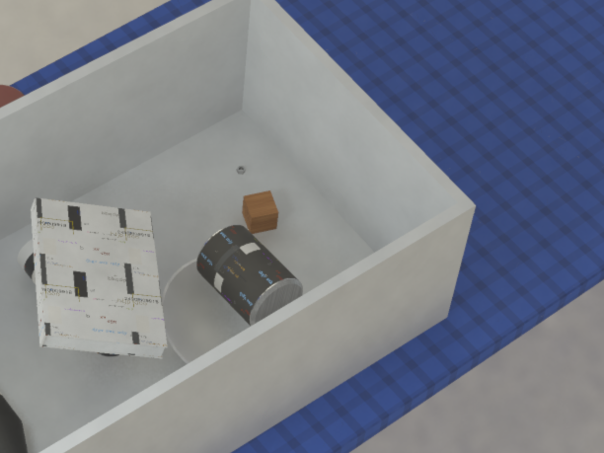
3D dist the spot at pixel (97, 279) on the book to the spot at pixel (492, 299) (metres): 0.51
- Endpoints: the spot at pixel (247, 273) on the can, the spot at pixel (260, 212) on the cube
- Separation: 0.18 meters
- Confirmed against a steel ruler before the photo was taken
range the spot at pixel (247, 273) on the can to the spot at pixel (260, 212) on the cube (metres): 0.18
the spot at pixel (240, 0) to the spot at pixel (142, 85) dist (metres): 0.16
